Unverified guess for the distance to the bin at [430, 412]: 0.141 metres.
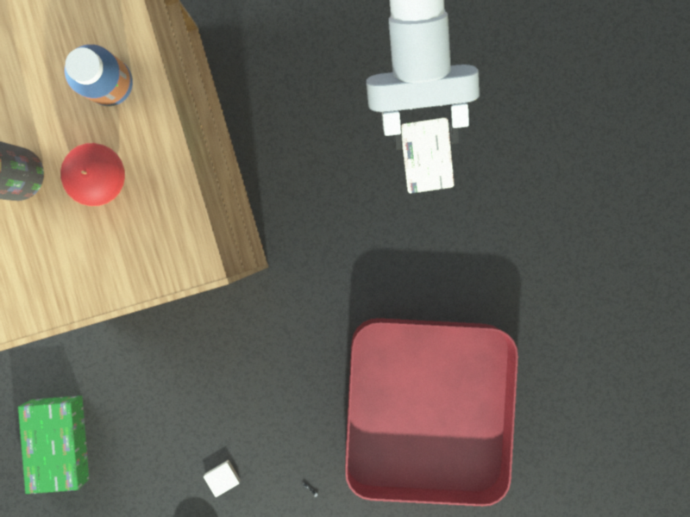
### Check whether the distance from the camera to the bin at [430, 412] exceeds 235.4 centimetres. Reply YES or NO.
NO.

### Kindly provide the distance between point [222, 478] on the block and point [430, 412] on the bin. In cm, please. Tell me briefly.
My estimate is 32.8 centimetres.

